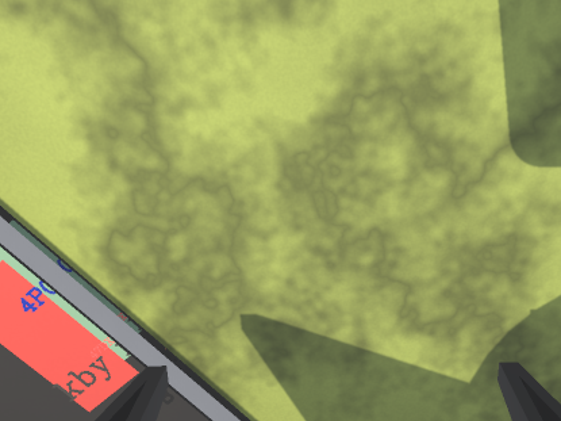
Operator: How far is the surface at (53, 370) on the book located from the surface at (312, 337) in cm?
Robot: 6.4
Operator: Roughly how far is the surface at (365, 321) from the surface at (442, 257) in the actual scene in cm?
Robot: 2.6
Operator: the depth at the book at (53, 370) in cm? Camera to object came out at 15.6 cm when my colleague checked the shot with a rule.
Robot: 15.6
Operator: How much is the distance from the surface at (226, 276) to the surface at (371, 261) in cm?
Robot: 3.6
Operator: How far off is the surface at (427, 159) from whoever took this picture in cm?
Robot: 14.3
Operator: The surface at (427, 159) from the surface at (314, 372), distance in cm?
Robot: 6.6
